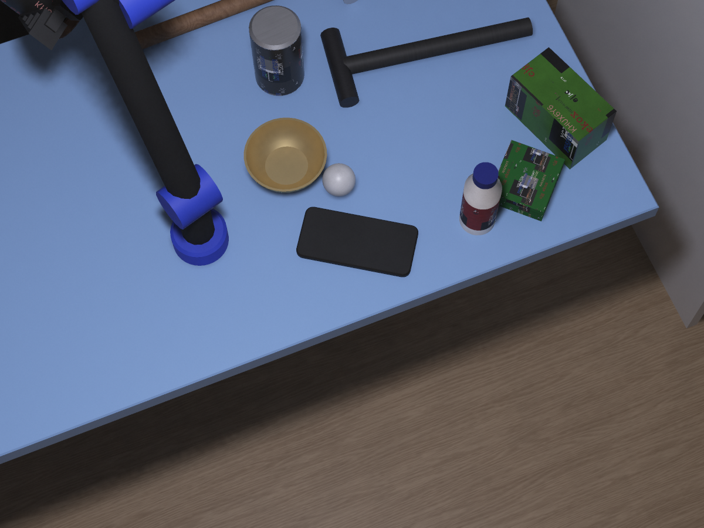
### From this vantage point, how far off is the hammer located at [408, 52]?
1.8 m.

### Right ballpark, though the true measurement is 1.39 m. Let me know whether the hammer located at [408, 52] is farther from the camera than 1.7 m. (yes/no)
No.

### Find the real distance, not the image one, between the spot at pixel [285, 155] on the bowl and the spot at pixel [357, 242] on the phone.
0.12 m.

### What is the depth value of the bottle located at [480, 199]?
1.26 m.

